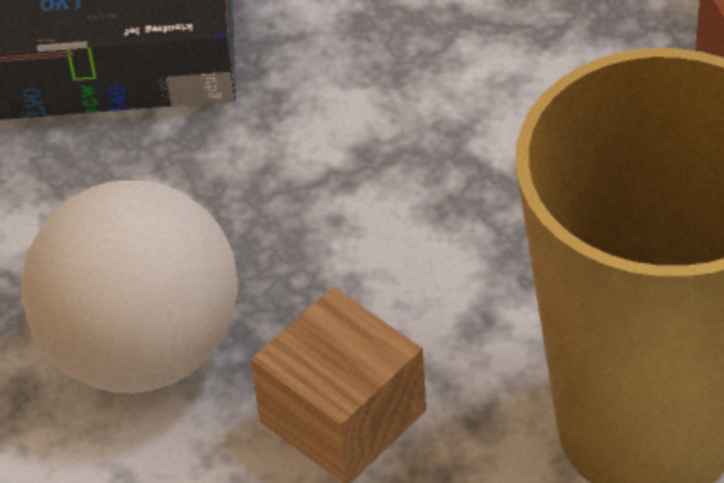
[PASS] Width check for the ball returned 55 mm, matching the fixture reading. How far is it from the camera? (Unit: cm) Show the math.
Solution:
True size = 5.5 cm (given)
Edges: (23, 287), (236, 287)
Size in pixels = 236 - 23 = 213 px
Focal length ≈ 2280 px
Distance = focal length · true size / size in pixels = 2280 · 5.5 / 213 = 58.9 cm
